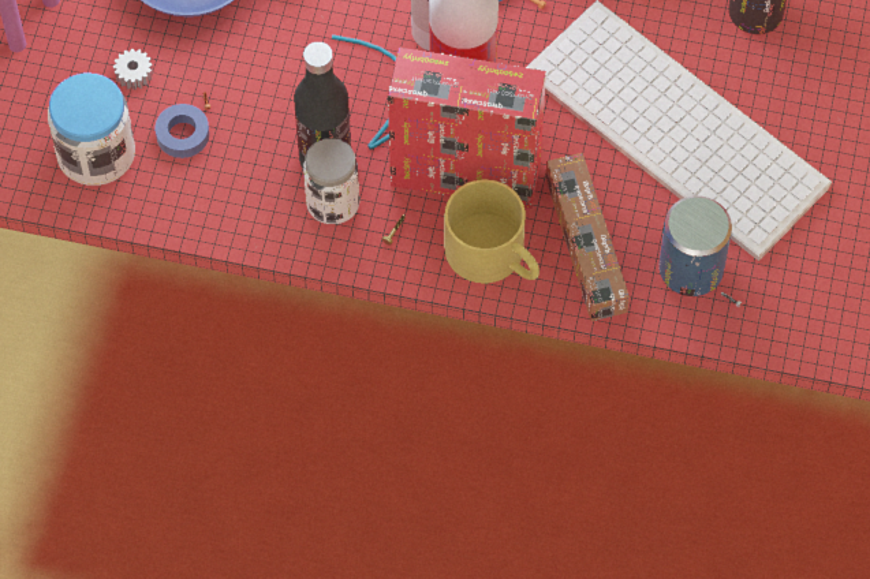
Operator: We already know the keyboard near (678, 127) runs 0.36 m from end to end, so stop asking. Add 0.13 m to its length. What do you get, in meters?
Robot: 0.49
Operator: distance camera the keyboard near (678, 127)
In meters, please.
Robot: 3.44
